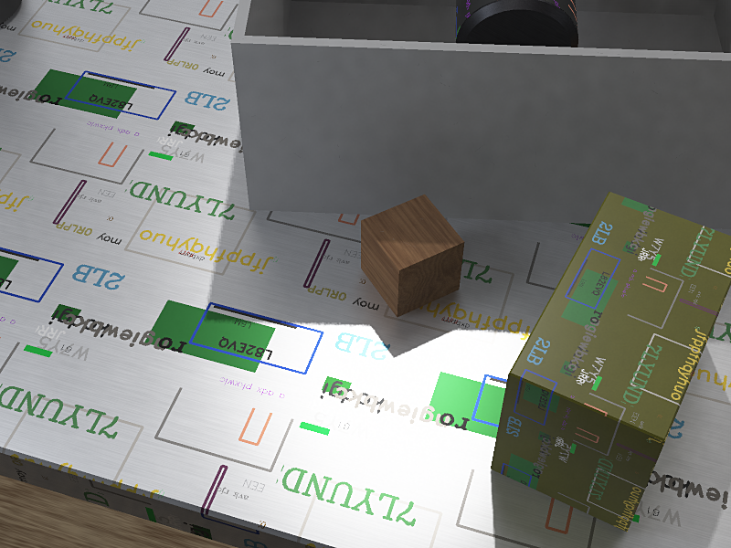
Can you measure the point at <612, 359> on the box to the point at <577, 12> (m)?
0.355 m
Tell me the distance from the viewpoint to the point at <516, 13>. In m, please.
0.564 m
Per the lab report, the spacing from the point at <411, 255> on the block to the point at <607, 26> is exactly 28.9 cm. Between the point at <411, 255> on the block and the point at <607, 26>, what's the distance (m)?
0.289 m
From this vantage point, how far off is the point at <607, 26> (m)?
0.767 m
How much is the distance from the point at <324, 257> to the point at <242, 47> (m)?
0.136 m
